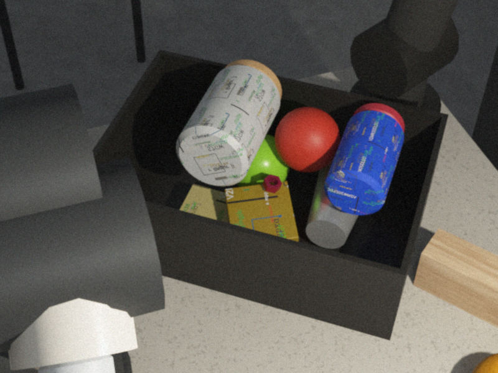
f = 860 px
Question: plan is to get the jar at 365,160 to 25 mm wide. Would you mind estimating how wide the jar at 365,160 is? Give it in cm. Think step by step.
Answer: Depth ≈ 98.4 cm
Opposite edges: (337, 149), (394, 168)
Apparent size = √((394 − 337)² + (168 − 149)²) = 60 px
Actual size = depth × apparent size / focal length = 98.4 × 60 / 860 = 6.9 cm
